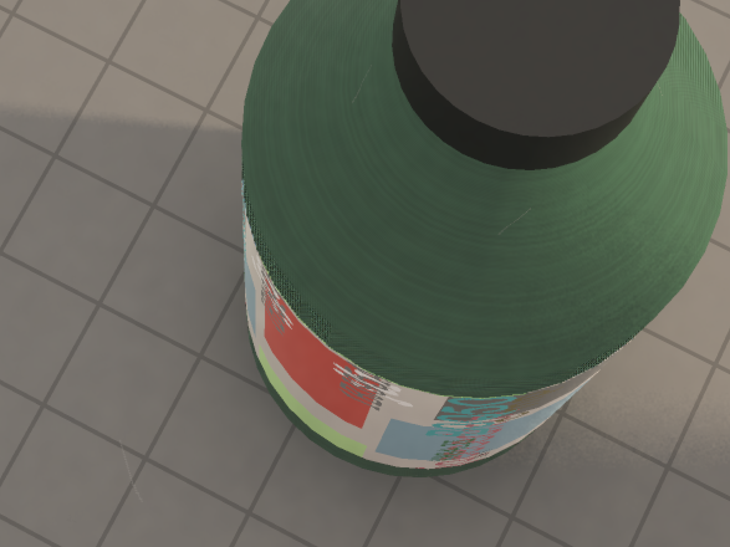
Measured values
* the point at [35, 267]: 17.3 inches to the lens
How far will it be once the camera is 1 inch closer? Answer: 16.3 inches
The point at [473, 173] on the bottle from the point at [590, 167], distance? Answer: roughly 0.7 inches
